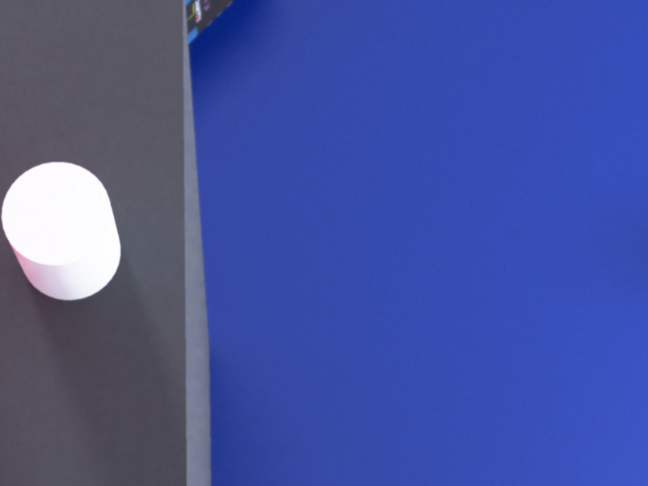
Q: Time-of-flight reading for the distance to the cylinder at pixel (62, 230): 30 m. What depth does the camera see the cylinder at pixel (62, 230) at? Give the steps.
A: 30 m can't be right, so I'll go by the picture.
True span: about 2.3 cm
Edges: (13, 249), (111, 212)
Apparent span = sqrt((111 - 13)^2 + (249 - 212)^2) = 105 px
Focal length: about 1370 px
Distance from the camera = focal length * true span / apparent span = 1370 * 2.3 / 105 = 30.0 cm
